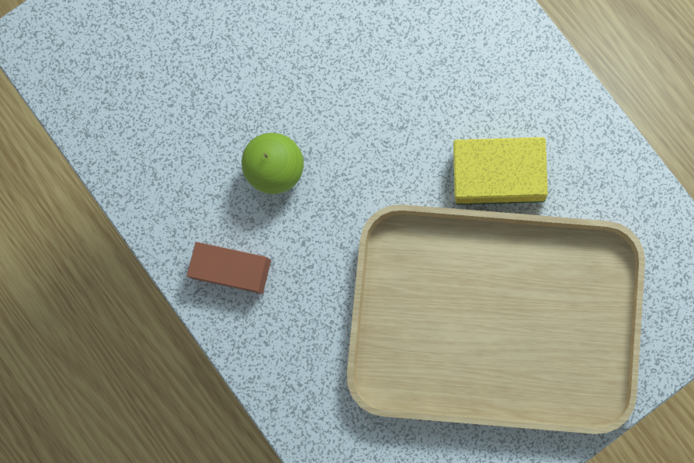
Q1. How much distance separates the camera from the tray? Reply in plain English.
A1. Maybe 41.3 inches.

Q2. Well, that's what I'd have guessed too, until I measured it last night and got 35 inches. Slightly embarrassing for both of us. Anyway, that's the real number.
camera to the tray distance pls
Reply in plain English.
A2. The camera is 35 inches from the tray.

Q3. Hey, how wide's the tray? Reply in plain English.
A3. 10.2 inches

